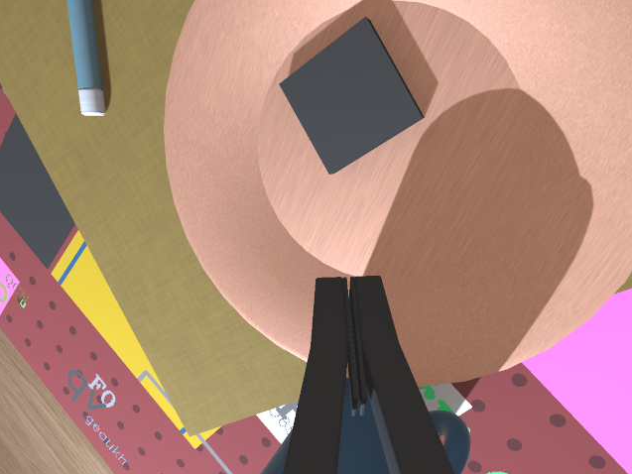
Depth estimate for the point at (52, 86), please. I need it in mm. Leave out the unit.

273

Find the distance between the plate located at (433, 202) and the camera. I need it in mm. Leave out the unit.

197

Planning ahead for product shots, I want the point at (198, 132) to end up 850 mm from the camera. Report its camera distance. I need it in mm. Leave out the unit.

224

